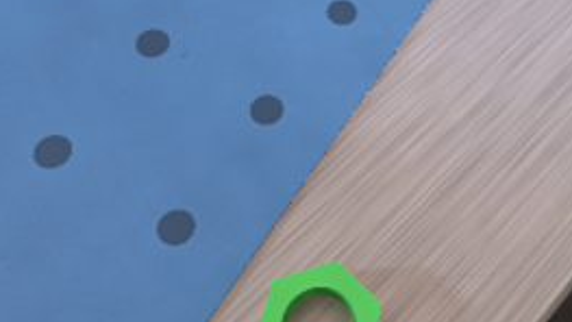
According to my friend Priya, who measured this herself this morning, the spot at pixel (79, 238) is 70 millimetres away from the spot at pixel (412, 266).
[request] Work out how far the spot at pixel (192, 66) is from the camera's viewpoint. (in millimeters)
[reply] 166
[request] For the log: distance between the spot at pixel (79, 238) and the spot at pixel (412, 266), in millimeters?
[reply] 70
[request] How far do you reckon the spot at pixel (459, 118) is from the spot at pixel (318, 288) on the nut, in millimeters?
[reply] 54
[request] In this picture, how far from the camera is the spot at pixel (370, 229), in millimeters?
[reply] 151
